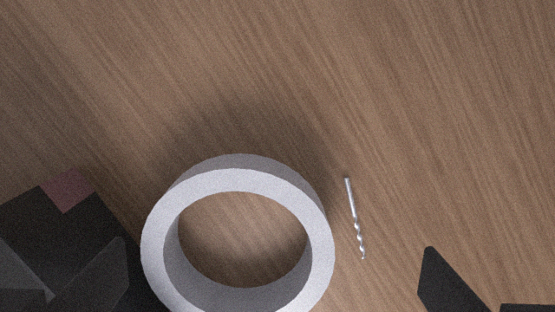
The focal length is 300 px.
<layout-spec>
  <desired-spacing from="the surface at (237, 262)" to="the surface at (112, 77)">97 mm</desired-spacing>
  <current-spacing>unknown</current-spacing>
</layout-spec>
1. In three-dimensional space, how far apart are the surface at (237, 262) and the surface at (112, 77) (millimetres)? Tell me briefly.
That's roughly 122 mm.
